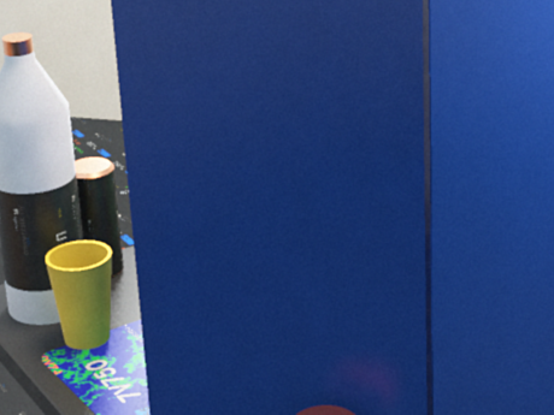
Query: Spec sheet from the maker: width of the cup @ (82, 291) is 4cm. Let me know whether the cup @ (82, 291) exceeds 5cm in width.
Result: Nope.
